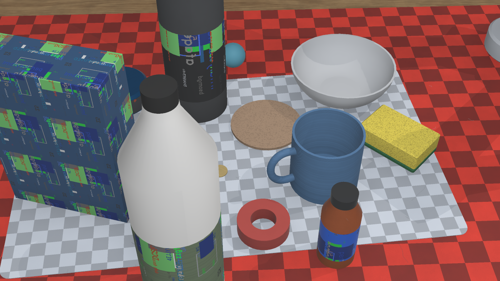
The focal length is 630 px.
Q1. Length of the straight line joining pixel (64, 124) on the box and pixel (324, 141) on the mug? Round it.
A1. 35 centimetres

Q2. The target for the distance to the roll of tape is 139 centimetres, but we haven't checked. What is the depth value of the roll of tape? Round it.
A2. 75 centimetres

